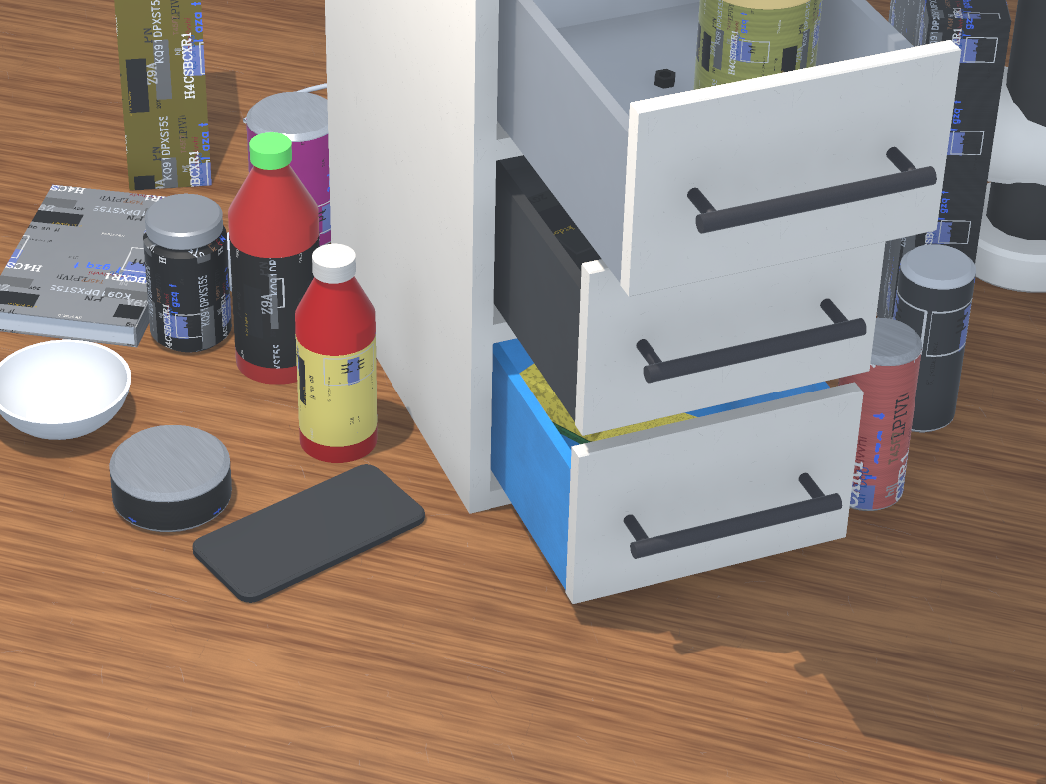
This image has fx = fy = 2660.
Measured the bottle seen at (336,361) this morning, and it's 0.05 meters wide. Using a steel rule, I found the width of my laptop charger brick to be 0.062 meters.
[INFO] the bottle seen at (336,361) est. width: 0.05 meters
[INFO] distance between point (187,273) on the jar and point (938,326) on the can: 0.49 meters
